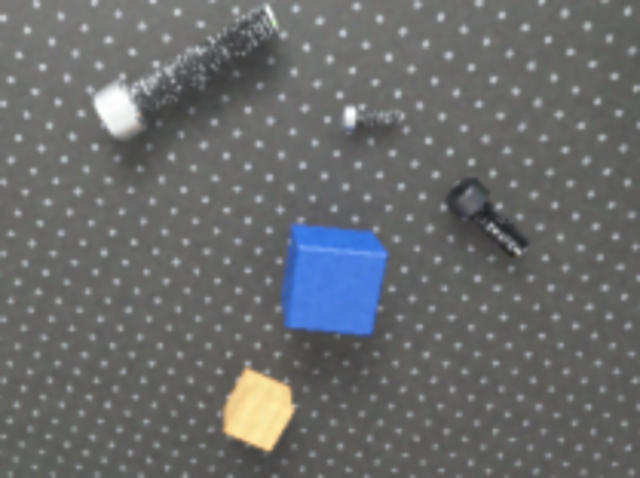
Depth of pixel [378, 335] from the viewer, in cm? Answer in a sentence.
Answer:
That's 35.5 centimeters.
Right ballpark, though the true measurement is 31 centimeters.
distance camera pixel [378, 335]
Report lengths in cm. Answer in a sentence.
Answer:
It's 31 centimeters away.
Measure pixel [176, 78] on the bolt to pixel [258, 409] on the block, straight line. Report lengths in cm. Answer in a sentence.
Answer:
I get 14.6 centimeters.
